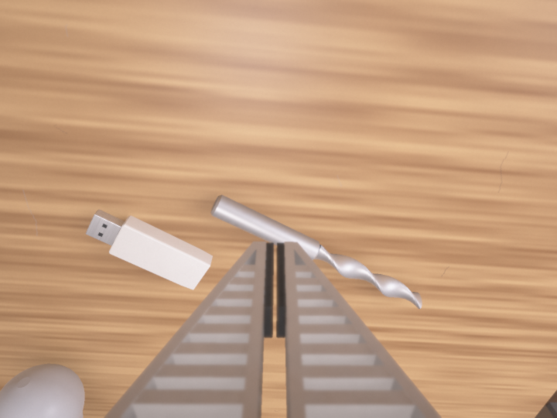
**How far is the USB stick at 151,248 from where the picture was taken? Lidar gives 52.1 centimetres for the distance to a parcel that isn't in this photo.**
15.5 centimetres

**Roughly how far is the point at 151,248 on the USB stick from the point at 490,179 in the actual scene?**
14.8 centimetres

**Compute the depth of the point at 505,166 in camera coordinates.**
14.5 centimetres

